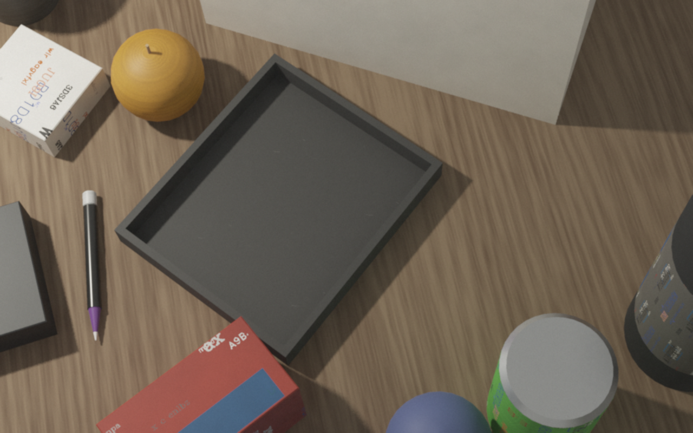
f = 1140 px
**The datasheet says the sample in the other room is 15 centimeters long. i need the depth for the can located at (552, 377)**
Roughly 70.5 centimeters.

